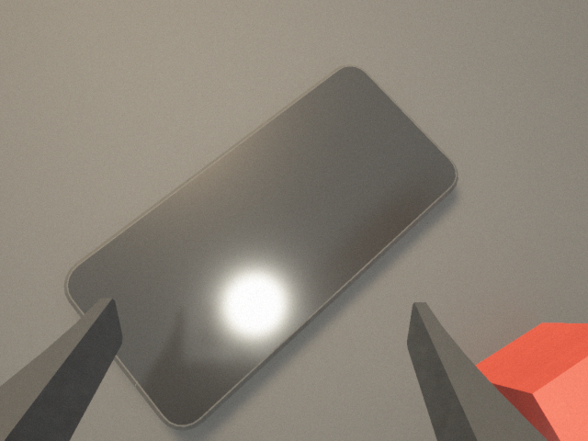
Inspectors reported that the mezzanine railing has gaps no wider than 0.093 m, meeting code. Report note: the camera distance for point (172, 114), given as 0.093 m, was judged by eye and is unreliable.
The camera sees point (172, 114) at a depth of 0.168 m.
